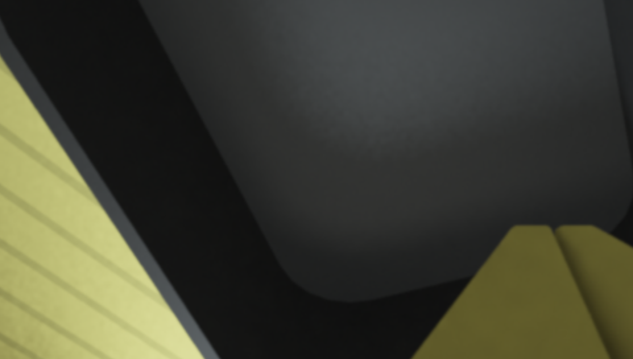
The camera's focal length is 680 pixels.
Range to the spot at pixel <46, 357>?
40.2 cm.

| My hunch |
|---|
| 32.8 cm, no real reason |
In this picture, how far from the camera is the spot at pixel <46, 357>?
40.2 cm.

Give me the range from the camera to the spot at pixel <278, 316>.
32.5 cm.

